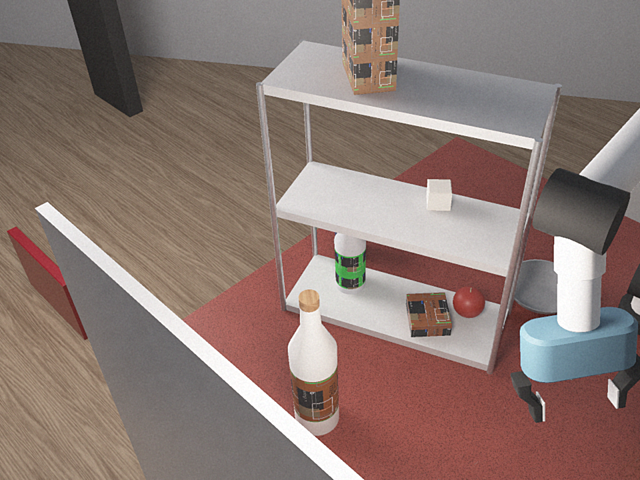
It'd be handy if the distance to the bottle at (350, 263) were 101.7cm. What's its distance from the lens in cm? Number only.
131
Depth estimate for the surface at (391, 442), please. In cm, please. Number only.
113.4
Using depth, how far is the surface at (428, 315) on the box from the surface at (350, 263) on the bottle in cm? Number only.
17.8
